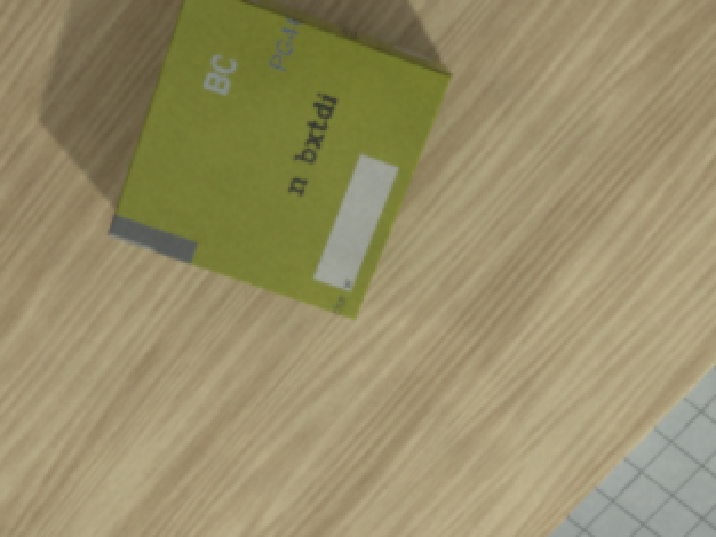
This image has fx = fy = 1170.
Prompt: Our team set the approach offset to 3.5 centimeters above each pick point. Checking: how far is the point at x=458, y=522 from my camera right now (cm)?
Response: 41.7 centimeters

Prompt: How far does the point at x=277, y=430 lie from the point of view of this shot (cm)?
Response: 40.4 centimeters

